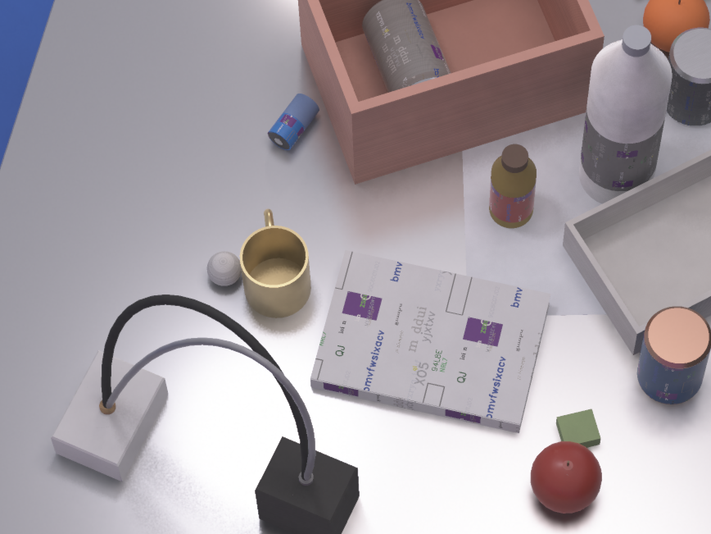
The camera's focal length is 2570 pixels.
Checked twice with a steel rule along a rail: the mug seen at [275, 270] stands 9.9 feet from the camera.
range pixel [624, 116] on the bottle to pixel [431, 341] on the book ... 1.1 feet
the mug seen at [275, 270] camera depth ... 9.9 feet
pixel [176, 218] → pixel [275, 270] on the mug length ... 0.5 feet
